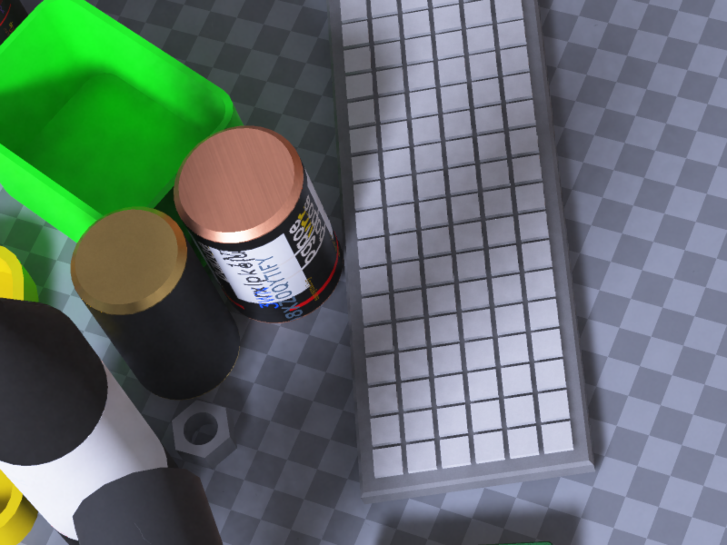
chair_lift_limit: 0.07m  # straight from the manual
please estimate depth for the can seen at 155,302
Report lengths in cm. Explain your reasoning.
Real size: about 6.5 cm
Endpoints: (107, 336), (204, 271)
Size in the image = sqrt((204 - 107)^2 + (336 - 271)^2) = 117 px
Focal length: about 2370 px
Depth = focal length * real size / size in the image = 2370 * 6.5 / 117 = 131.7 cm
